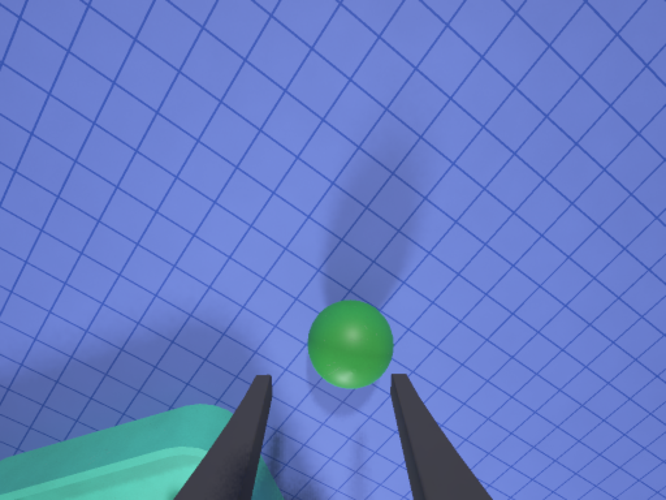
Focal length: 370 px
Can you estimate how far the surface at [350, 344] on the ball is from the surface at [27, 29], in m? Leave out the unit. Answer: 0.177
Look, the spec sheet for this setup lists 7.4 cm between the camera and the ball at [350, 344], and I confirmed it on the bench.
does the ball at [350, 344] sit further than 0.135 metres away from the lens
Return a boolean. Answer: False
